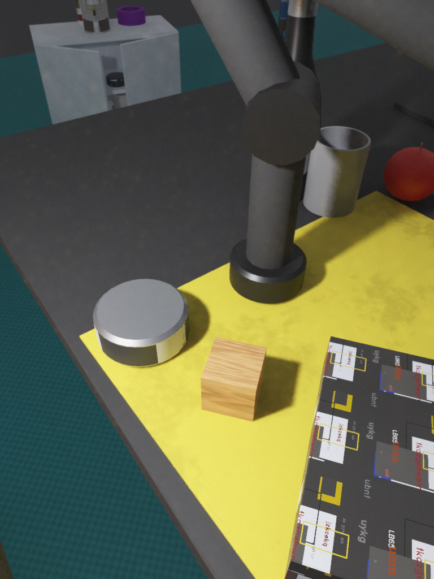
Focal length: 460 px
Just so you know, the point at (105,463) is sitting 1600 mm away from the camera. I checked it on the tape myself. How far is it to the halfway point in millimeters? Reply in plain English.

Going by the figure you gave, it's 800 mm.

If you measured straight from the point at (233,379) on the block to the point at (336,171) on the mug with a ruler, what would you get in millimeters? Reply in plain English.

I get 370 mm.

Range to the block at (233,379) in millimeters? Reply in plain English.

418 mm.

